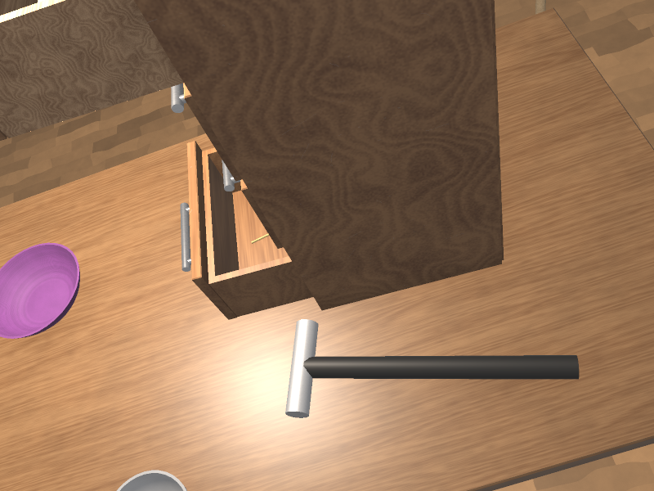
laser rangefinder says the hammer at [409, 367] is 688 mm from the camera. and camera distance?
688 mm

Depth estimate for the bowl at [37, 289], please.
910 mm

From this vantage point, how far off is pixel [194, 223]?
744 mm

